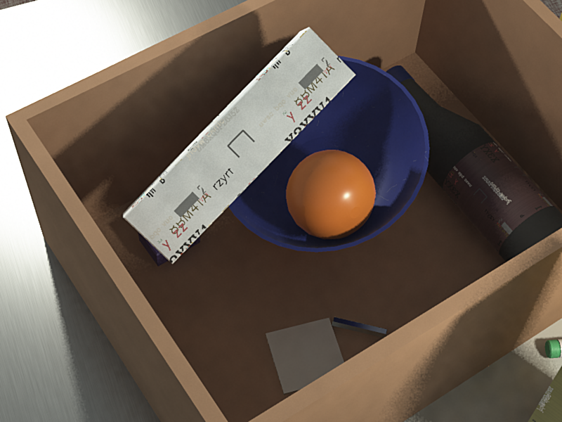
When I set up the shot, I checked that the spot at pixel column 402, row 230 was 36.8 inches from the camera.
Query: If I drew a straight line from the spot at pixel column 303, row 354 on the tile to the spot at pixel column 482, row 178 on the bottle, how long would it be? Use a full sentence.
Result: The straight-line distance between the spot at pixel column 303, row 354 on the tile and the spot at pixel column 482, row 178 on the bottle is 8.1 inches.
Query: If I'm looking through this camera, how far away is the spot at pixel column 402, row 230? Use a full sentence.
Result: The spot at pixel column 402, row 230 sits 36.8 inches from the camera.
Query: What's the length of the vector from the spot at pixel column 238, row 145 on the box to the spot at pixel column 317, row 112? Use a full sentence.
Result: From the spot at pixel column 238, row 145 on the box to the spot at pixel column 317, row 112 it is 2.4 inches.
